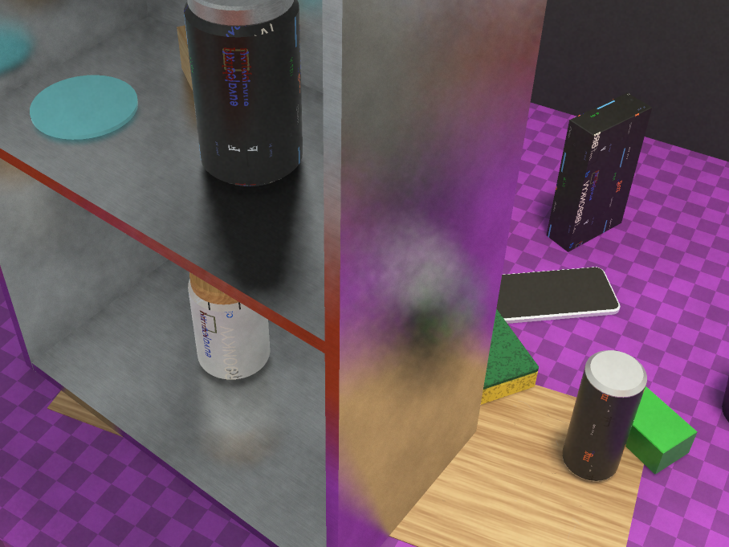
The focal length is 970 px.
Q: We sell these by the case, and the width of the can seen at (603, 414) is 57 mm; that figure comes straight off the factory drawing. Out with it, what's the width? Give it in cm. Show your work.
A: Real size = 5.7 cm (your figure)
No estimate is needed, so the answer is 5.7 cm.
